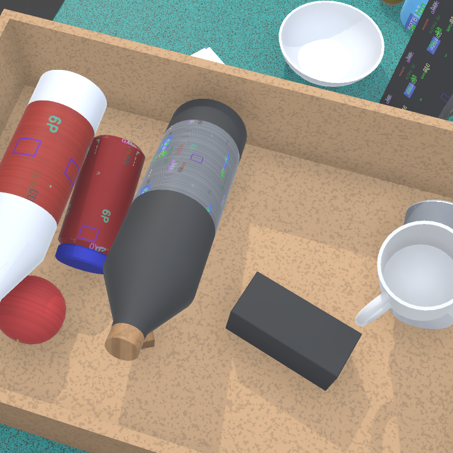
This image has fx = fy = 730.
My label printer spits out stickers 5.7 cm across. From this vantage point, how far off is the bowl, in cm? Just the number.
93.6
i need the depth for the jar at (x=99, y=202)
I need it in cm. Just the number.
74.8
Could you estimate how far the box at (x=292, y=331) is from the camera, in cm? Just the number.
71
